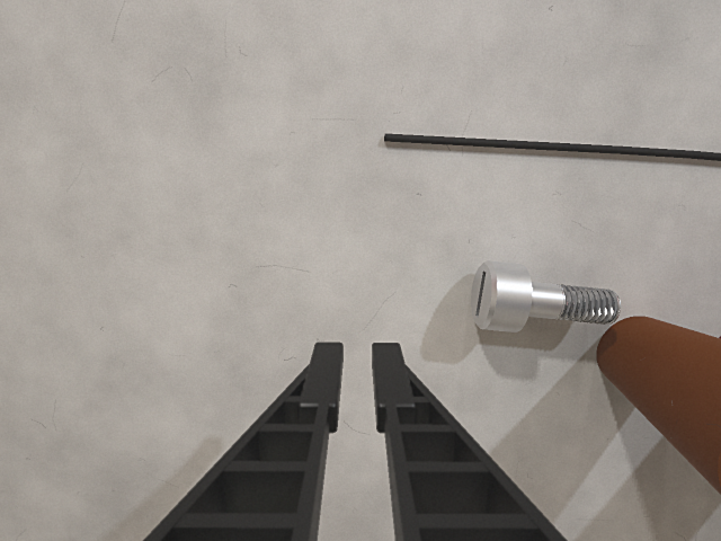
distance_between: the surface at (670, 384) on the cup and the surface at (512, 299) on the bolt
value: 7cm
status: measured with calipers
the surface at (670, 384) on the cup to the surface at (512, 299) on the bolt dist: 7cm
